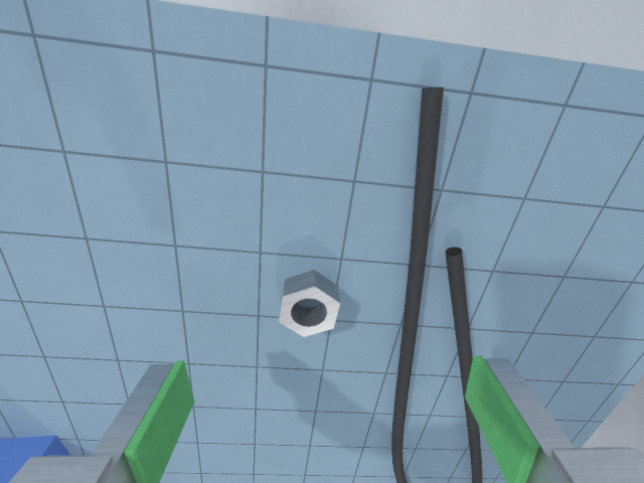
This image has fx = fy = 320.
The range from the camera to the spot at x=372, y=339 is 13 cm.
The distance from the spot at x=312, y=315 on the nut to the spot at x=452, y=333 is 6 cm.
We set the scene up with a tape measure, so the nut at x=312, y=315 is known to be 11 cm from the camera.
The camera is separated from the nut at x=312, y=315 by 11 cm.
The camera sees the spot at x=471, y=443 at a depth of 15 cm.
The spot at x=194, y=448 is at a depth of 15 cm.
